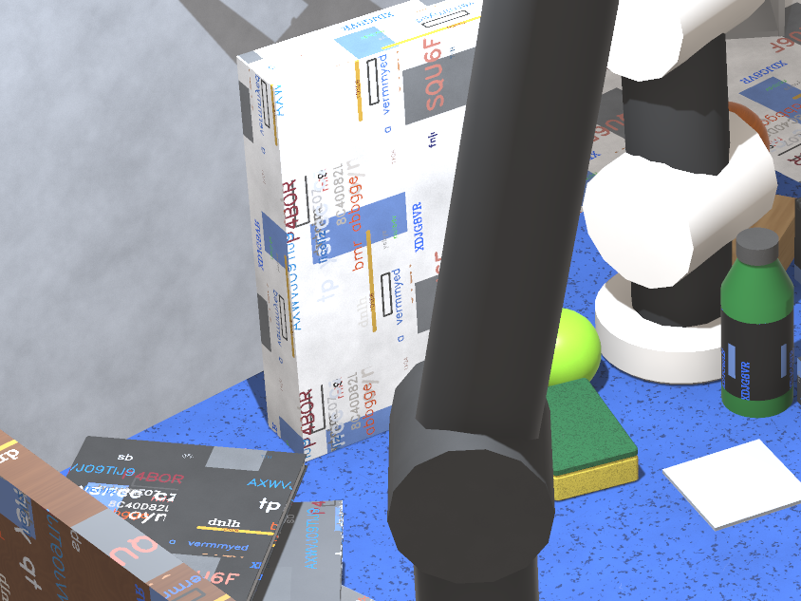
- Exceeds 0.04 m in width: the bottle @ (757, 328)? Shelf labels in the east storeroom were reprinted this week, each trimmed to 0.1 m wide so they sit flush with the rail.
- Yes.
